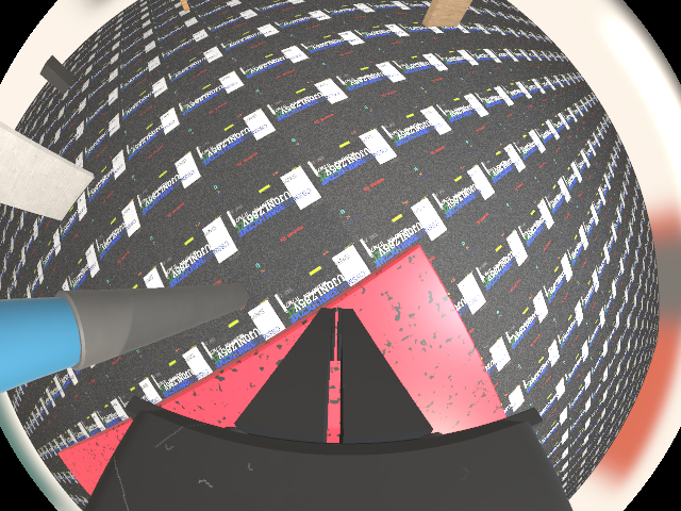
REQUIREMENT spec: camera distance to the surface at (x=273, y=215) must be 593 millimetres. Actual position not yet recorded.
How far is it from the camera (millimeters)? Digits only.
786
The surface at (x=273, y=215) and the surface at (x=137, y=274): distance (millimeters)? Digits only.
635
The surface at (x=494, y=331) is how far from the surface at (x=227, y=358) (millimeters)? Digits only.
1062
